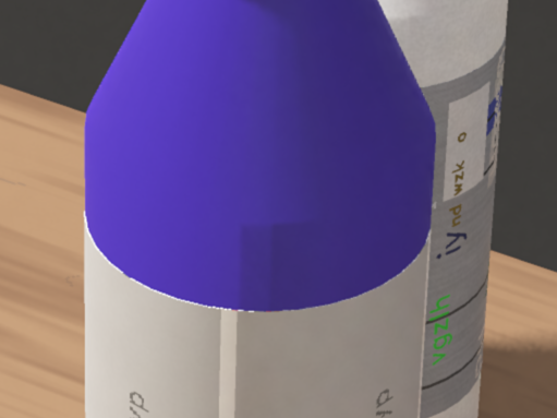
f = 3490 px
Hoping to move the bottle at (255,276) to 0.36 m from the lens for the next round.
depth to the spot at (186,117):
0.532 m
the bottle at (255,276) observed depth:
0.537 m
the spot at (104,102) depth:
0.548 m
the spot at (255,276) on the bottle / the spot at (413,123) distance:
0.035 m
